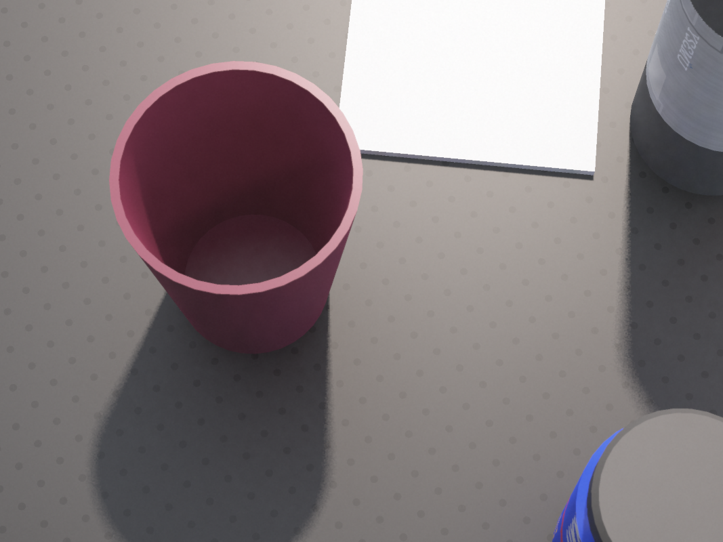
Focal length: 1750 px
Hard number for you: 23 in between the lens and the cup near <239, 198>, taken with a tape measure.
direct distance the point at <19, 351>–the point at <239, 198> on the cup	3 in
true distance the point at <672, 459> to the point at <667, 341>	4 in
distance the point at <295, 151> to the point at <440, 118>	3 in
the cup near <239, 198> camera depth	23 in
